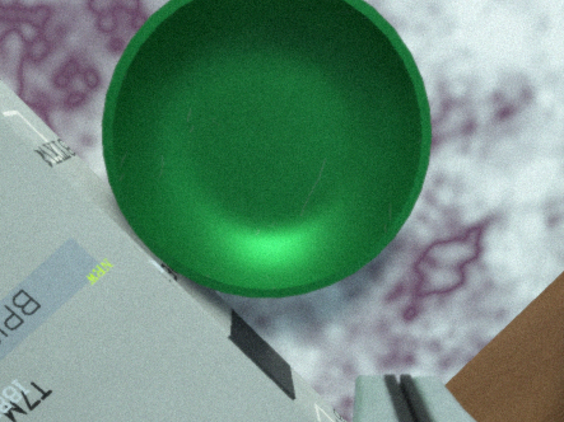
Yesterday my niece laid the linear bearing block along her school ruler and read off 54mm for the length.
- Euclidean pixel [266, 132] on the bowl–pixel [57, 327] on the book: 85mm
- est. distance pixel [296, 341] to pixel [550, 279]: 93mm
